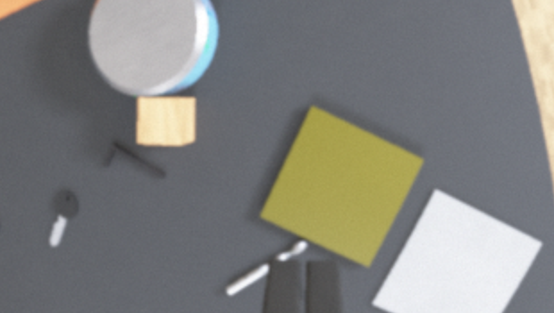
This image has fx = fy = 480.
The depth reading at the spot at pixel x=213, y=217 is 33.6 centimeters.
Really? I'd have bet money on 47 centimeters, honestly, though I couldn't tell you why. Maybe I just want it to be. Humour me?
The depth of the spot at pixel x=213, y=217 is 33.6 centimeters.
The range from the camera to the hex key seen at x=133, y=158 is 33.4 centimeters.
